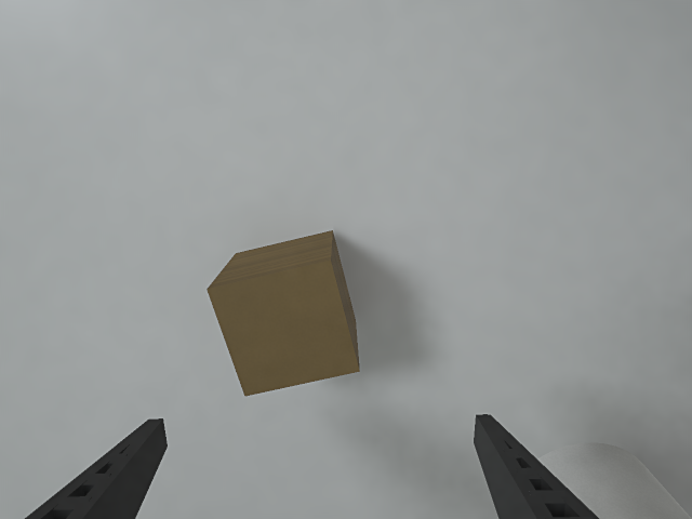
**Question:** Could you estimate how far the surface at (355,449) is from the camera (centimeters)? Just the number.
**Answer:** 20.4

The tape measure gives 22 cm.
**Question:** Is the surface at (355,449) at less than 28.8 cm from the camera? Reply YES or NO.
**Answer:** YES.

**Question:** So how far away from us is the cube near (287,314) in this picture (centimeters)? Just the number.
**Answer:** 15.1

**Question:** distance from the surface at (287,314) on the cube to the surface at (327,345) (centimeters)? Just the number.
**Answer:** 1.8

